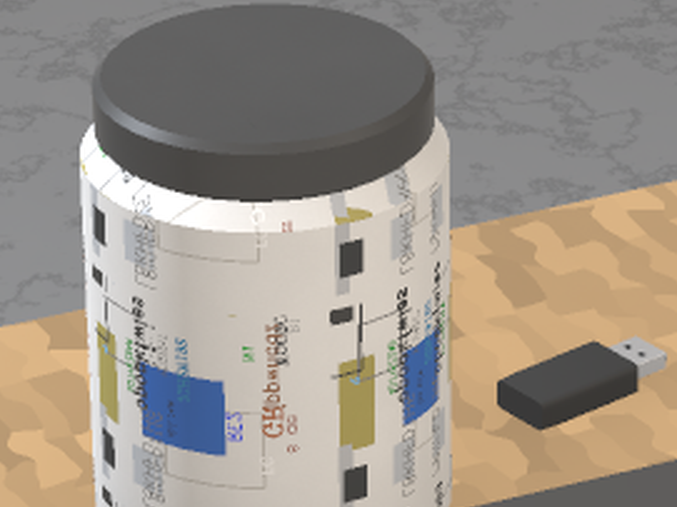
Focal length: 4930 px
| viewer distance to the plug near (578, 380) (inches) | 49 |
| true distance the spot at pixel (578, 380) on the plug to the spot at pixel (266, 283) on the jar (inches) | 6 |
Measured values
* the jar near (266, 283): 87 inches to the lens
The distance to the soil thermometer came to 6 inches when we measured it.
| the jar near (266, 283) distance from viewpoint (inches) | 87 |
